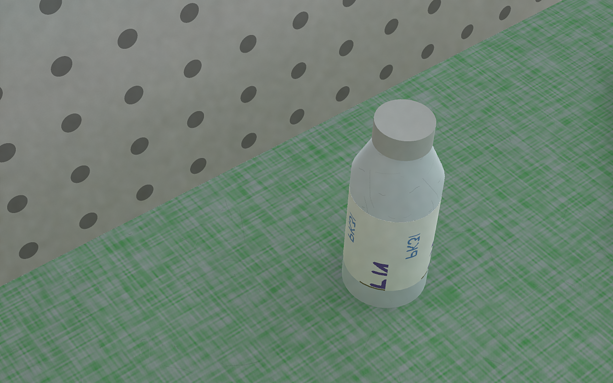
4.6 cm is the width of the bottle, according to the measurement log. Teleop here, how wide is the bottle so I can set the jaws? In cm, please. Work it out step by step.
Real size = 4.6 cm, as given
So the width is 4.6 cm.
